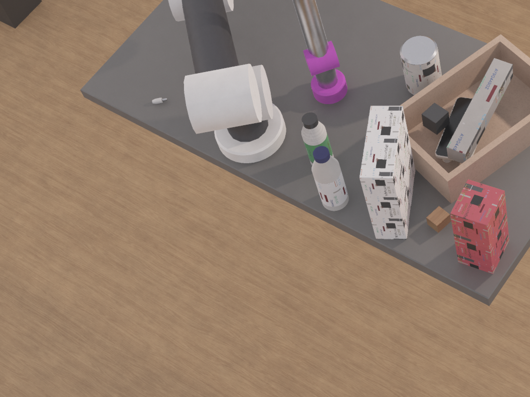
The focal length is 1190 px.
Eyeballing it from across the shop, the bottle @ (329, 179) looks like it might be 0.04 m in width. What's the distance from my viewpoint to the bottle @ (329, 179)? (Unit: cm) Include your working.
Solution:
Real size: about 5.1 cm
Opposite edges: (315, 182), (342, 174)
Size in pixels = sqrt((342 - 315)^2 + (182 - 174)^2) = 28 px
Distance = focal length * real size / size in pixels = 1190 * 5.1 / 28 = 216.8 cm
